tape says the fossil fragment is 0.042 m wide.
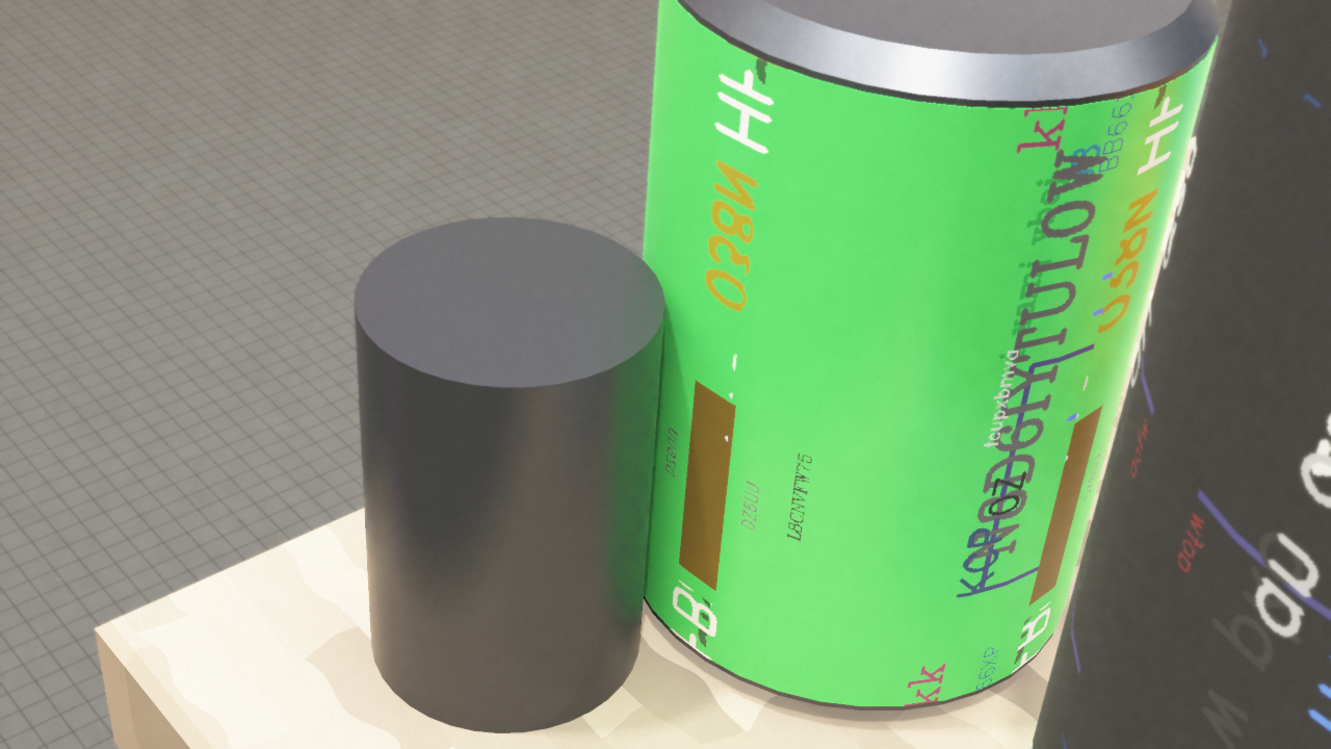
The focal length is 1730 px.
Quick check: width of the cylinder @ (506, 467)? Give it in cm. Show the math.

Distance from the camera ≈ 24.5 cm
Opposite edges: (363, 475), (652, 475)
Size in the image = 652 - 363 = 289 px
Physical size = distance from the camera * size in the image / focal length = 24.5 * 289 / 1730 = 4.1 cm
